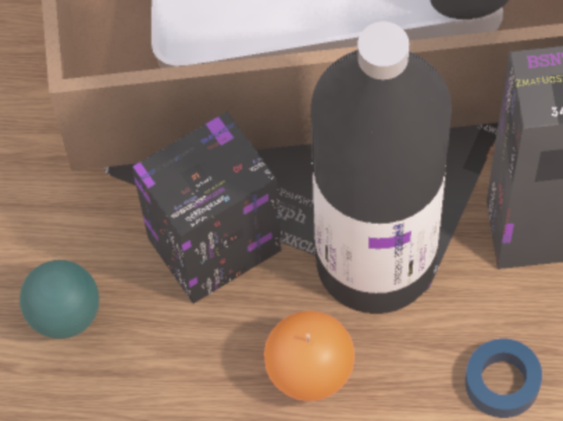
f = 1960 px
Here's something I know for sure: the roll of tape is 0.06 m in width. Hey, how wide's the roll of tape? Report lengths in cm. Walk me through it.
Physical span = 6.0 cm (your figure)
So the width is 6.0 cm.
